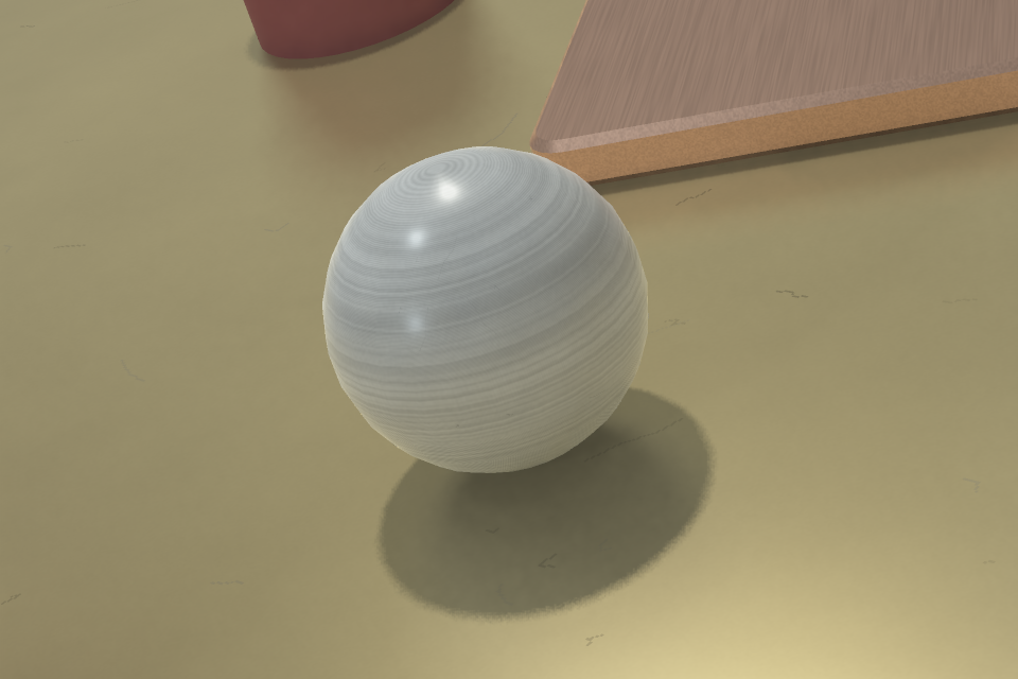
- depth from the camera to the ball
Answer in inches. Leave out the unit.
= 15.3
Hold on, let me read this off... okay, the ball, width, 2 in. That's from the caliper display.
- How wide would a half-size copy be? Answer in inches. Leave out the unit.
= 1
